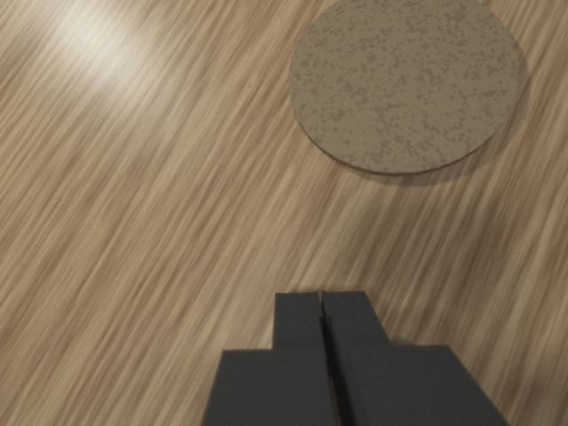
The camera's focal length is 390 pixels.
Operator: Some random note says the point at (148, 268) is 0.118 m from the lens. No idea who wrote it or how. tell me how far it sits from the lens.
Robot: 0.162 m
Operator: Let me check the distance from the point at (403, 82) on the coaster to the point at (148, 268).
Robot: 0.131 m
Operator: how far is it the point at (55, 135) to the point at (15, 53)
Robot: 0.063 m
